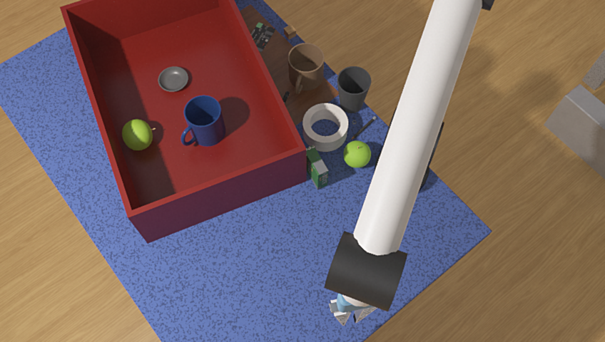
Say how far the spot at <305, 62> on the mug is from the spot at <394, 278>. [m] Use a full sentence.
A straight line from the spot at <305, 62> on the mug to the spot at <394, 278> would be 0.832 m long.
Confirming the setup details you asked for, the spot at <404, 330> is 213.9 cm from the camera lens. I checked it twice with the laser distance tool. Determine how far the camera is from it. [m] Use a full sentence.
The depth of the spot at <404, 330> is 2.139 m.
